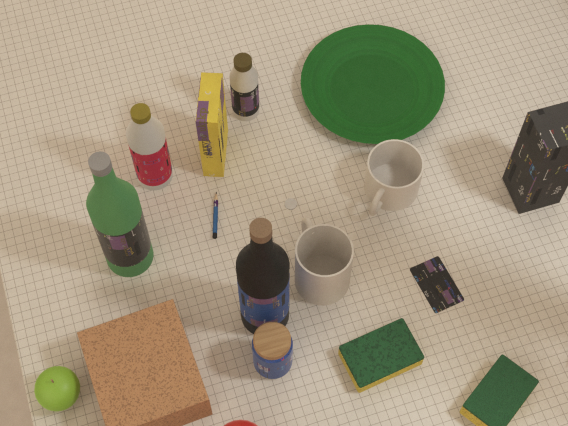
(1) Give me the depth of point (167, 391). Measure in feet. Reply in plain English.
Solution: 5 ft from the camera.
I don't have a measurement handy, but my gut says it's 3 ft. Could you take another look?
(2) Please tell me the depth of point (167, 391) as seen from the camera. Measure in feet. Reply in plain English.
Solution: Depth: 5 ft.
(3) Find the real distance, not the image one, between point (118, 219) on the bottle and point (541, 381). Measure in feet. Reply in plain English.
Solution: It comes to 2 ft.
